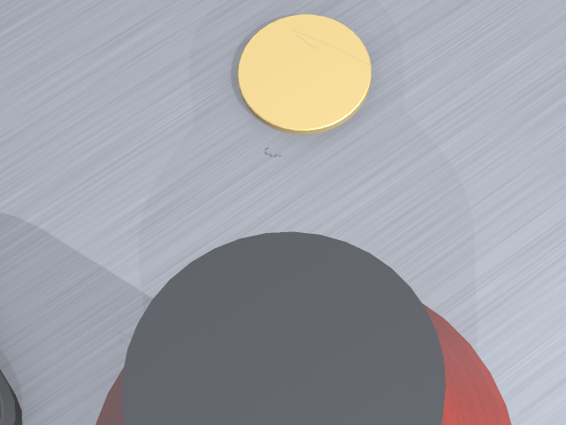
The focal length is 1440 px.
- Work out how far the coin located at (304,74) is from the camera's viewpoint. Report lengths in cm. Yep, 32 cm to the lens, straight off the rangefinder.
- The camera sees the coin located at (304,74) at a depth of 32 cm.
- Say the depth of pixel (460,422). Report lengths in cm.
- The distance between the lens and pixel (460,422) is 17.9 cm.
